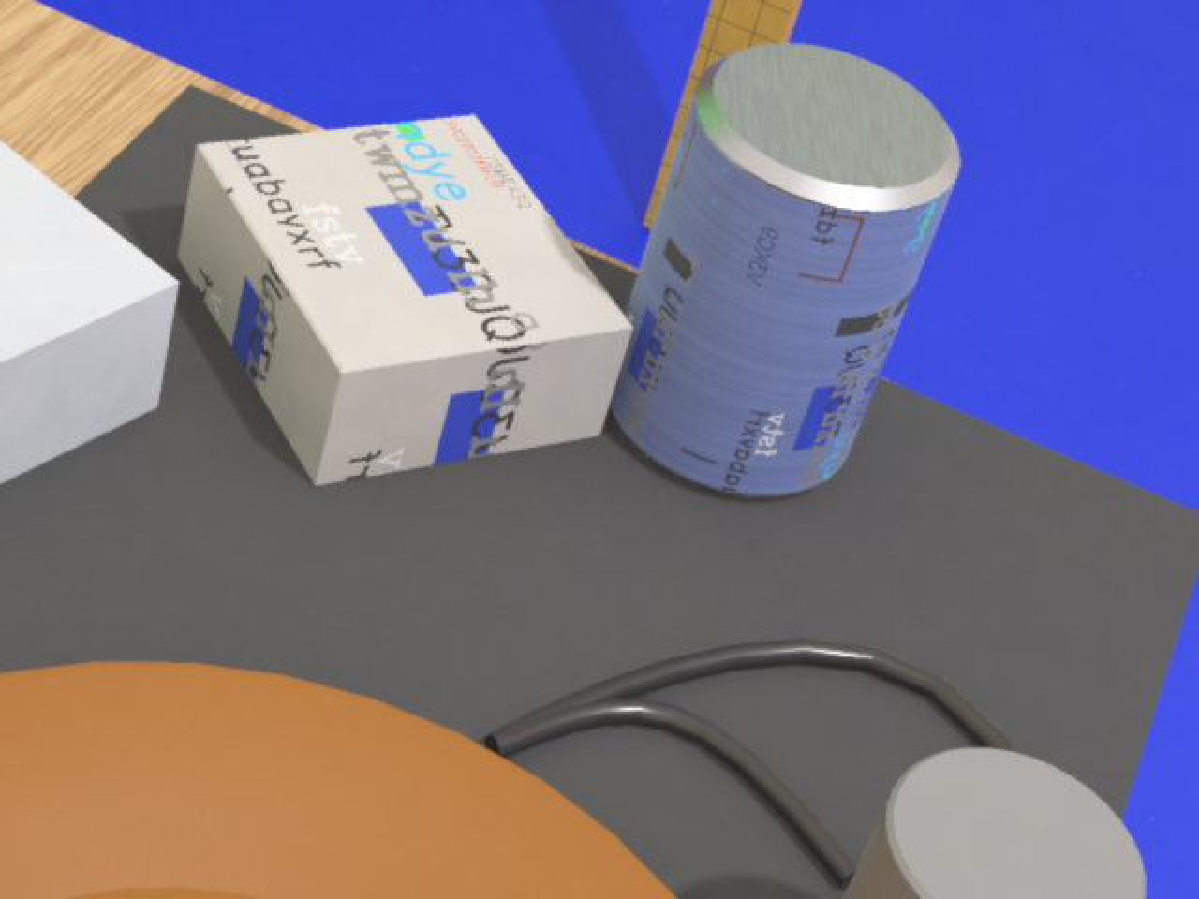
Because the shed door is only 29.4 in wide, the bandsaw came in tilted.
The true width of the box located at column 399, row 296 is 4.1 in.
